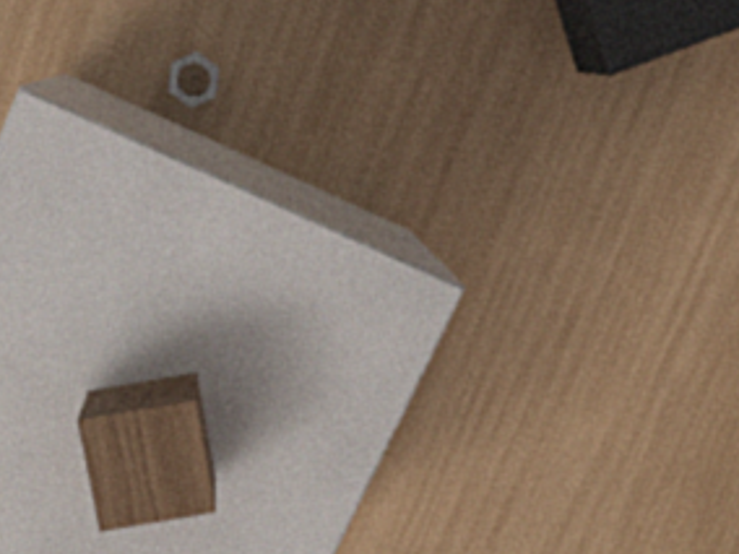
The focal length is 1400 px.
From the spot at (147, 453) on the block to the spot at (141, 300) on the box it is 36 millimetres.
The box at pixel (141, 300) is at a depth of 299 millimetres.
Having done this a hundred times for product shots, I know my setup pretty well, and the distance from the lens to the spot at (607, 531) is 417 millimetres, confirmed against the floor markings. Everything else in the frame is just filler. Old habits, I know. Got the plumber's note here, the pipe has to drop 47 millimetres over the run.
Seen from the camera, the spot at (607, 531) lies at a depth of 417 millimetres.
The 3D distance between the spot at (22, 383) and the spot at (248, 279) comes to 54 millimetres.
